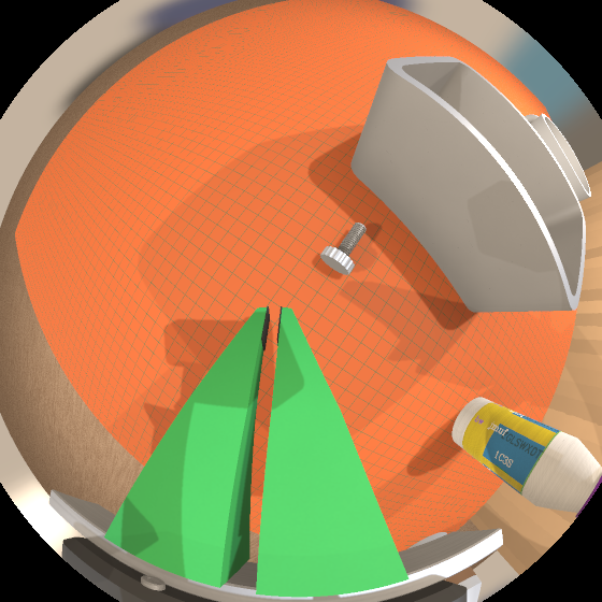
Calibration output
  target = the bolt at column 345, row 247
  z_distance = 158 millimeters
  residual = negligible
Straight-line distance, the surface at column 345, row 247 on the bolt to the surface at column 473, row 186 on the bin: 102 millimeters.
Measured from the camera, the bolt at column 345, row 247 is 158 millimeters away.
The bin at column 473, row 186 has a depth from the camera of 89 millimeters.
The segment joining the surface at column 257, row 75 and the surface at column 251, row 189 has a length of 220 millimeters.
